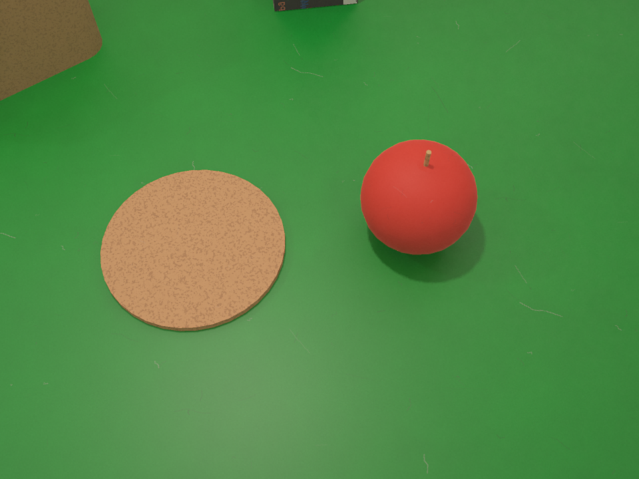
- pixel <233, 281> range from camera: 0.353 metres
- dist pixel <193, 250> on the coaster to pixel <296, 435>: 0.117 metres
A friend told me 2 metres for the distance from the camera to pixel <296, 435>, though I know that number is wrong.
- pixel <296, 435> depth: 0.314 metres
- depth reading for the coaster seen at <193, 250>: 0.362 metres
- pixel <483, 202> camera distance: 0.385 metres
